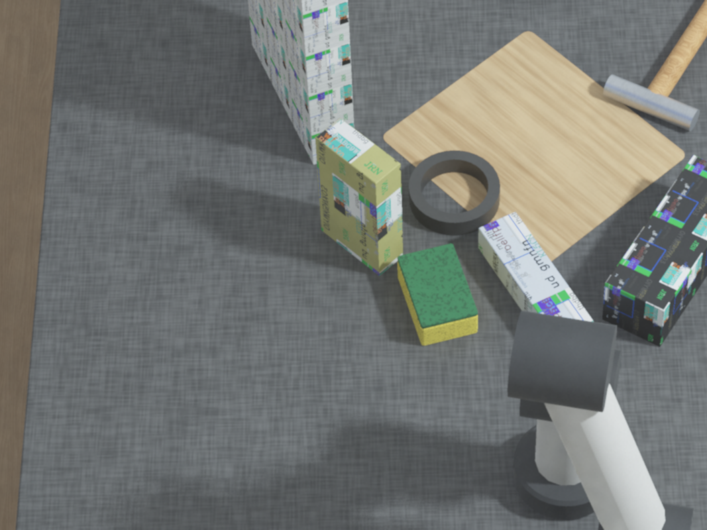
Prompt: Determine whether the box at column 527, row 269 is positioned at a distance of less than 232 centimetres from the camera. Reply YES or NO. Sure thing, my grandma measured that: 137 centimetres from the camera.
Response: YES.

